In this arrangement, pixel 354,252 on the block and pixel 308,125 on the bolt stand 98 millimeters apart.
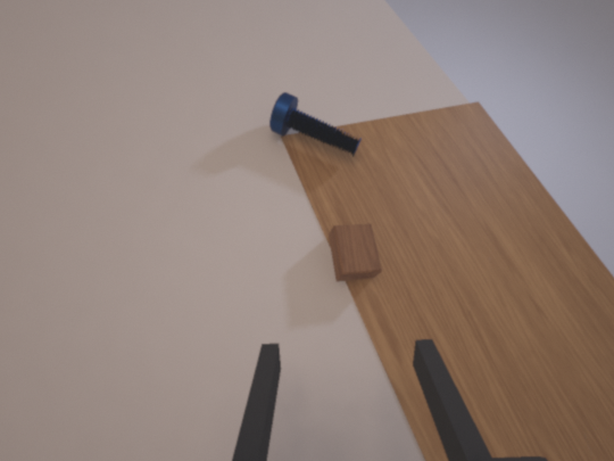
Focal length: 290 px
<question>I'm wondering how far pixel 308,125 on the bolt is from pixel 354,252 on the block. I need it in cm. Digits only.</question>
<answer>9.8</answer>
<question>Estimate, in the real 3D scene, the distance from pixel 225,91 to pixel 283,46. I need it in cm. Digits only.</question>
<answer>8.1</answer>
